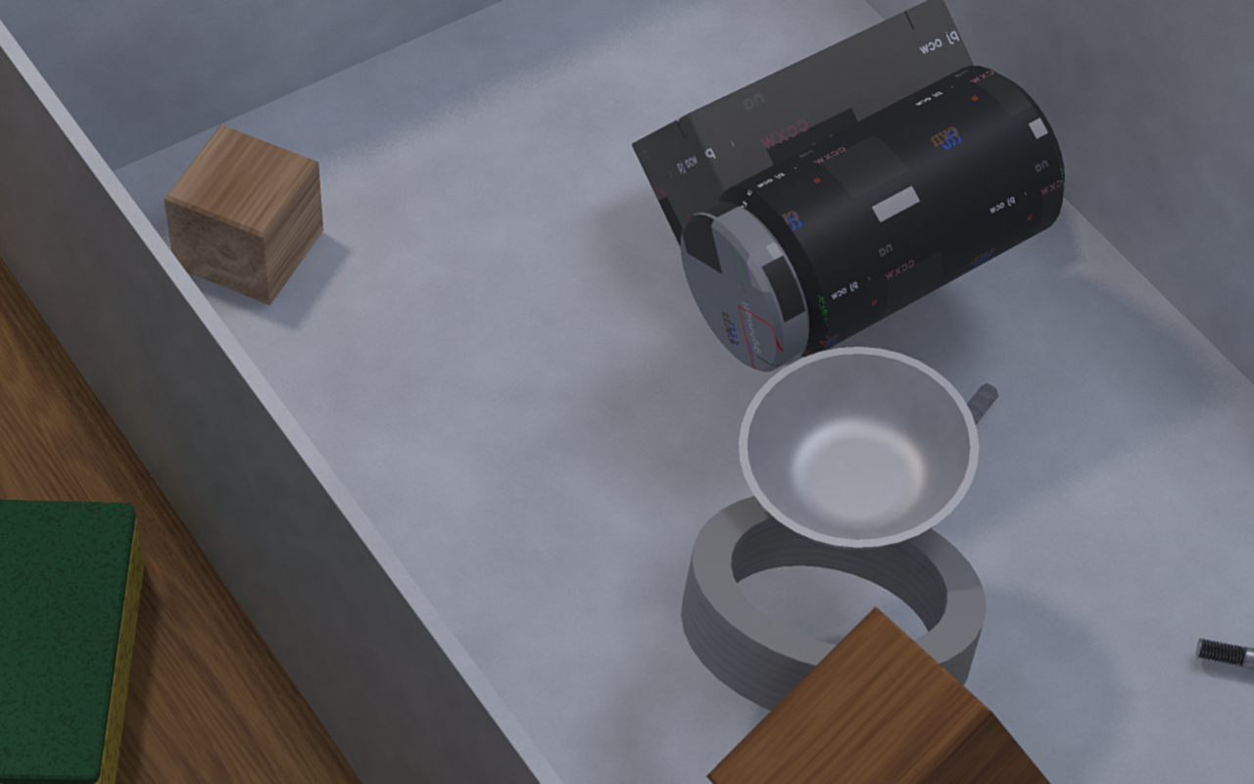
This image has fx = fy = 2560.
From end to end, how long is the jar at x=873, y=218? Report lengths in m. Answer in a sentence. Along its longest axis, the jar at x=873, y=218 measures 0.148m.
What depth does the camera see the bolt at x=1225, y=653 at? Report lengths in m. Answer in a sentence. The depth of the bolt at x=1225, y=653 is 0.948m.
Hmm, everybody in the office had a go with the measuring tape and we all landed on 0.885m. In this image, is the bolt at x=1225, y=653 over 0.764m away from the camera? yes
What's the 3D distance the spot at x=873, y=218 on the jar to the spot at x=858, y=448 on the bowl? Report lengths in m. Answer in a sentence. From the spot at x=873, y=218 on the jar to the spot at x=858, y=448 on the bowl it is 0.079m.
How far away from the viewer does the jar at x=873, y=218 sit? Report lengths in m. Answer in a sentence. The distance between the lens and the jar at x=873, y=218 is 0.871m.
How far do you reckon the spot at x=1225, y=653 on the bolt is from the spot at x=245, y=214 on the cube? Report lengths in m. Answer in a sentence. The vector from the spot at x=1225, y=653 on the bolt to the spot at x=245, y=214 on the cube has a length of 0.385m.
